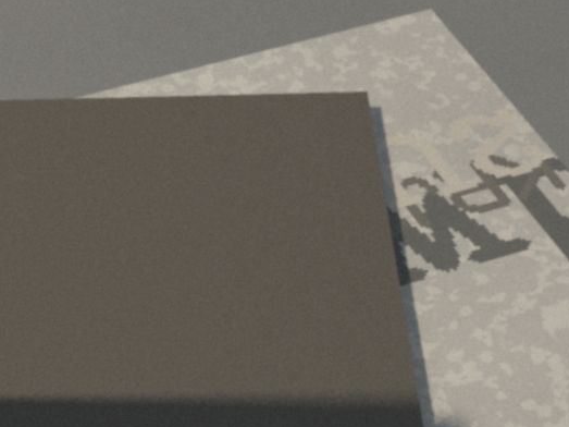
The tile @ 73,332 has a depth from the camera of 426 mm.
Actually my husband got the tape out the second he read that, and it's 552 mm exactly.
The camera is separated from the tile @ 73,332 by 552 mm.
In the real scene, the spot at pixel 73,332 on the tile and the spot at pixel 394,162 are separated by 96 mm, point to point.
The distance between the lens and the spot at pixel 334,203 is 588 mm.
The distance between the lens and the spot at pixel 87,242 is 575 mm.
